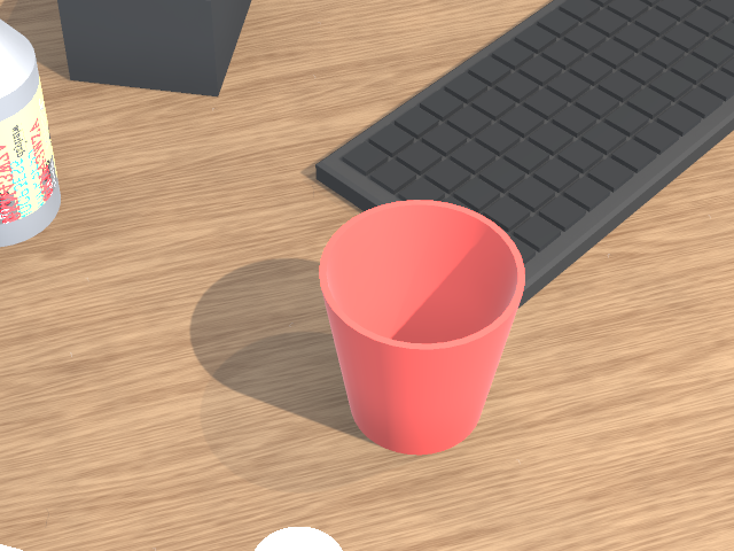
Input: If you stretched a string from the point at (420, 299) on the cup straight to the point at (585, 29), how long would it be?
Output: 23.5cm.
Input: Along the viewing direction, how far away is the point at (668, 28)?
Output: 86.9cm.
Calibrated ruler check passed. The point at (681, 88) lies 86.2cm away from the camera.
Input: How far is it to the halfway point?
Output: 43.1cm.
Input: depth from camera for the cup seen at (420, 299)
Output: 73.1cm.
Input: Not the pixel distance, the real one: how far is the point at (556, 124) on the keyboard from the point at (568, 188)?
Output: 5.1cm.
